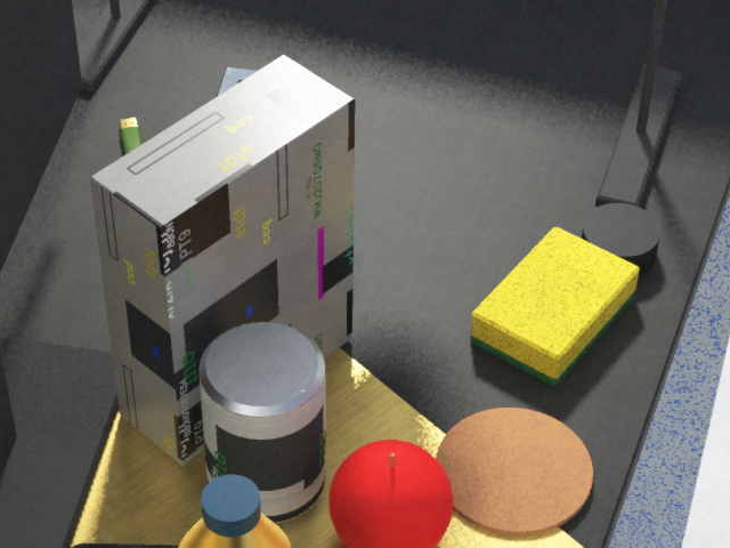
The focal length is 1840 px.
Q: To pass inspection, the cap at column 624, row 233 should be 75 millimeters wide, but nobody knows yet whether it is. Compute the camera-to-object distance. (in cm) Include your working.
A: True size ~ 5.6 cm
Edge pixels: (592, 211), (656, 252)
Size in the image = sqrt((656 - 592)**2 + (252 - 211)**2) = 76 px
Distance = focal length * true size / size in the image = 1840 * 5.6 / 76 = 135.6 cm
